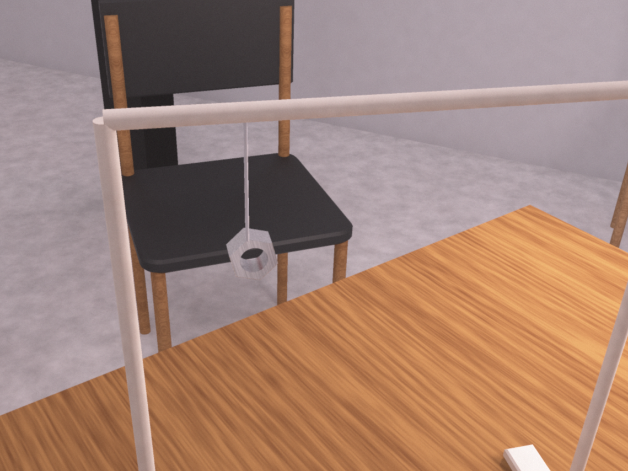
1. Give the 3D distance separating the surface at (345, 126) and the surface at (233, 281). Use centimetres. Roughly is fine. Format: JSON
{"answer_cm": 129}
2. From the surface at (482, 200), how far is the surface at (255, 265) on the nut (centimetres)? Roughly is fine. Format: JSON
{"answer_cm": 228}
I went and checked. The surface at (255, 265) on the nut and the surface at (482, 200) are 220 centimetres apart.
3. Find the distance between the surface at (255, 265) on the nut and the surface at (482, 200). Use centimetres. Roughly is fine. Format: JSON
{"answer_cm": 220}
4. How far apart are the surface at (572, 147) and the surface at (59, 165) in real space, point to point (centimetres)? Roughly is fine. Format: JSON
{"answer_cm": 191}
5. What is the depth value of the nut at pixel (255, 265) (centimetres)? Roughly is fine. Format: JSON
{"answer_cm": 41}
